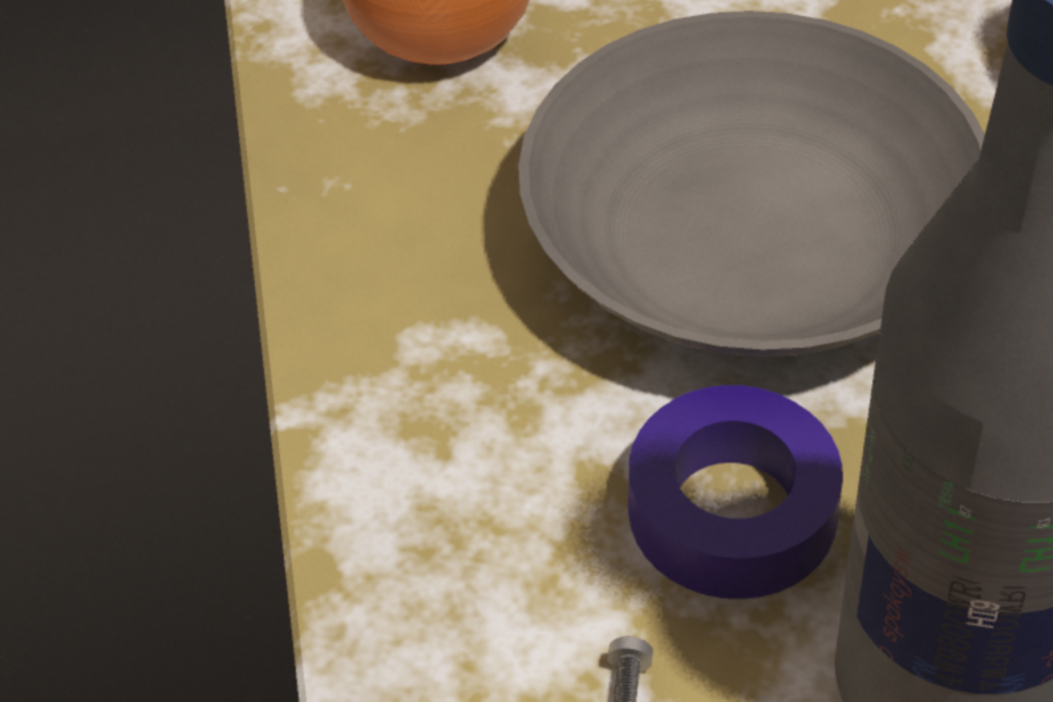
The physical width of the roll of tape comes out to 6 cm.
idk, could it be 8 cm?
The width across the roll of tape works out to 6 cm.
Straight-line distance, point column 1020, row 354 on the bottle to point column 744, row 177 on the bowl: 25 cm.
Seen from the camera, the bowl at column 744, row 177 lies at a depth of 64 cm.
